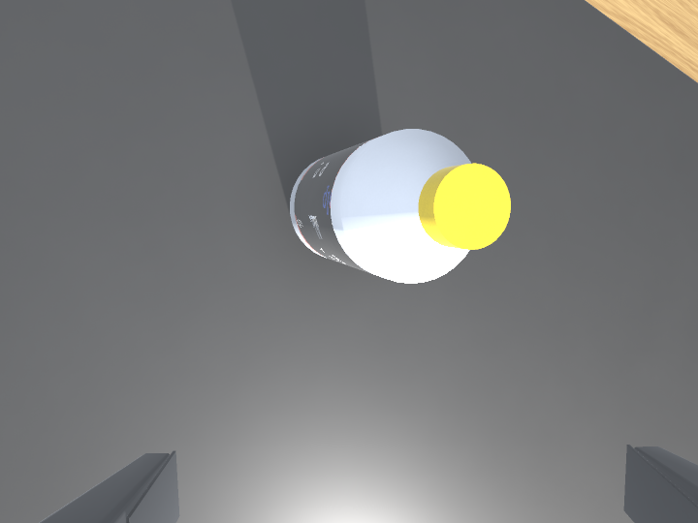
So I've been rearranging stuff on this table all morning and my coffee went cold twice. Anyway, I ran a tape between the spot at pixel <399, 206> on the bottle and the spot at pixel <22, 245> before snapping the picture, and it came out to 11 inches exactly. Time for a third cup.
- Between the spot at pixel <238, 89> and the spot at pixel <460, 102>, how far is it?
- roughly 7.4 inches
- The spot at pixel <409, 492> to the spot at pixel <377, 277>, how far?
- roughly 7.8 inches
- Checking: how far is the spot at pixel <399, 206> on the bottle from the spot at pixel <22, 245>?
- 11 inches
